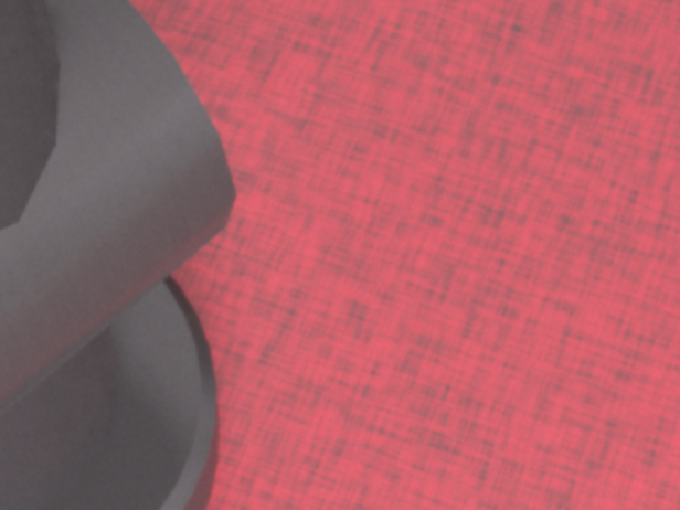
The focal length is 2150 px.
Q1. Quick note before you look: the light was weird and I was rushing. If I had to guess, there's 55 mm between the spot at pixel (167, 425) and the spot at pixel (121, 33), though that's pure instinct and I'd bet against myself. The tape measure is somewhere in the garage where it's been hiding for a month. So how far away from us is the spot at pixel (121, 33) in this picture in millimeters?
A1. Roughly 458 mm from the viewpoint.

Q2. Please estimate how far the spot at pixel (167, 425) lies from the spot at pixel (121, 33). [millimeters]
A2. Somewhere around 146 mm.

